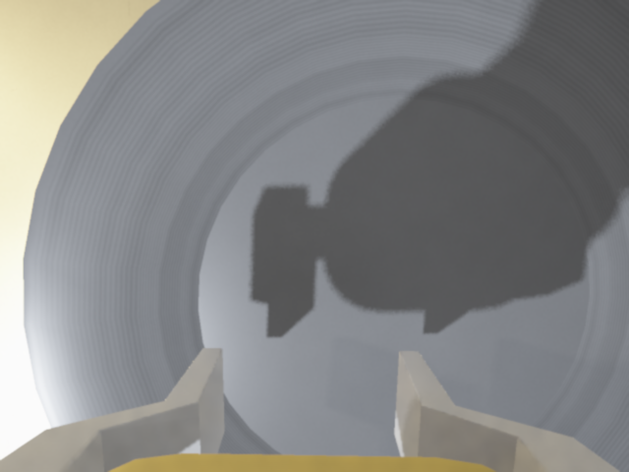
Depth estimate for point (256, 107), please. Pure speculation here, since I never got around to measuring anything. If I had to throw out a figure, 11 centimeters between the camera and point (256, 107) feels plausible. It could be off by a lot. around 13.7 centimeters
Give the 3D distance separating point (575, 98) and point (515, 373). around 9 centimeters
